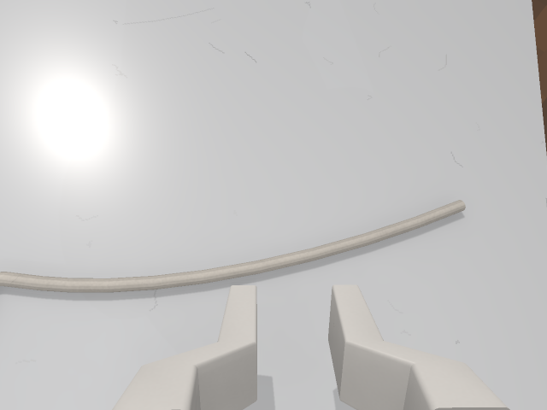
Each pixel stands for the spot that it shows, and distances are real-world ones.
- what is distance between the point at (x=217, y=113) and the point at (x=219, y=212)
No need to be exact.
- A straight line from the point at (x=217, y=113) to the point at (x=219, y=212) would be 4 centimeters long.
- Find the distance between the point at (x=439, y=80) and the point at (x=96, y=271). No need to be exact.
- The 3D distance between the point at (x=439, y=80) and the point at (x=96, y=271) comes to 16 centimeters.
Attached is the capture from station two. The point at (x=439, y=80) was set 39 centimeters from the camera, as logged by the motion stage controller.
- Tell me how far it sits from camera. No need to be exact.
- In camera coordinates, the point at (x=439, y=80) has a depth of 39 centimeters.
